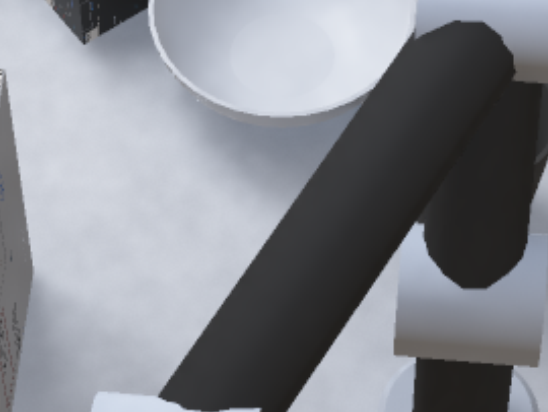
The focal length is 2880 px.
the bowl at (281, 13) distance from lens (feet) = 5.8
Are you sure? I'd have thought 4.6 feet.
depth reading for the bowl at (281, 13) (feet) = 5.8
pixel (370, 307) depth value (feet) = 5.4
